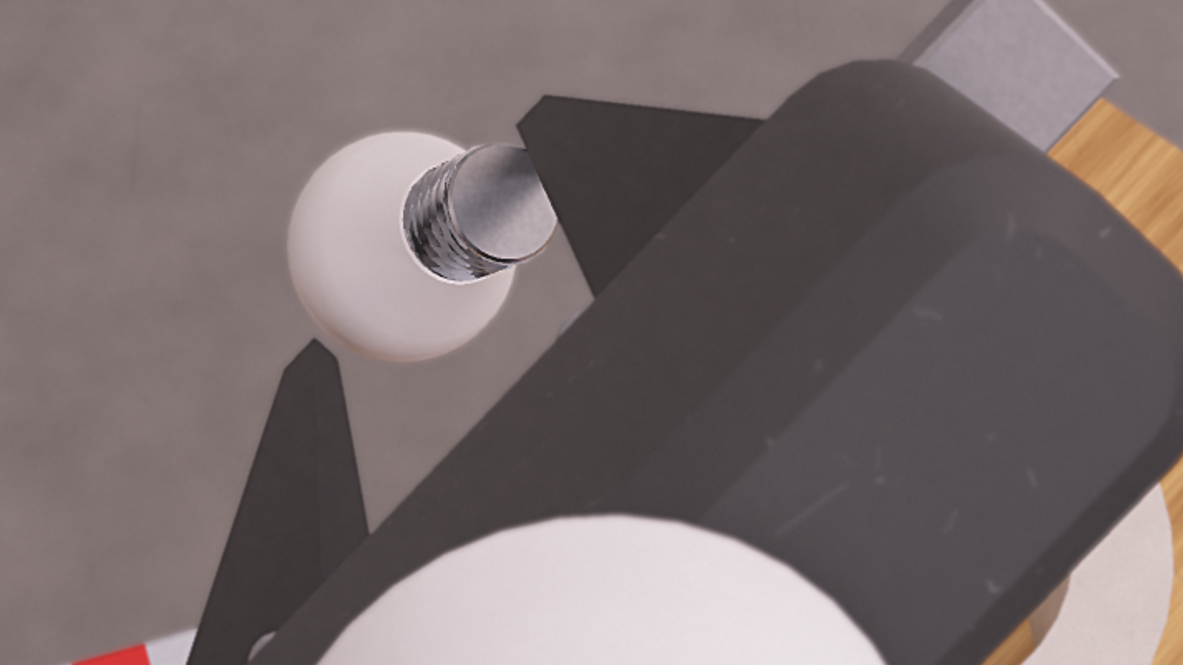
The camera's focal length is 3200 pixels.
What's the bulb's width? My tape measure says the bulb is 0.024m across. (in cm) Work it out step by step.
True size ≈ 2.4 cm (from the question)
There's nothing to calculate: the width is 2.4 cm.
